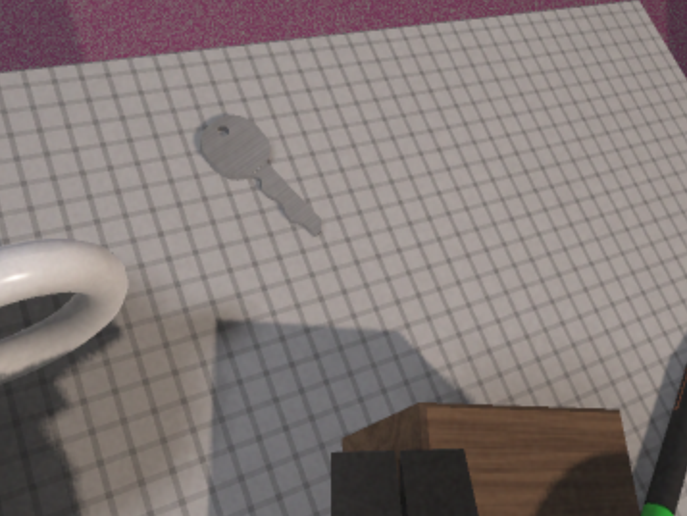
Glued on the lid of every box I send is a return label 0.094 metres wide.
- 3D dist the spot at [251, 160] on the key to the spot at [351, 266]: 0.048 metres
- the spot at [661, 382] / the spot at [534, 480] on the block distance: 0.118 metres
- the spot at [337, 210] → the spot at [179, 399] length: 0.081 metres
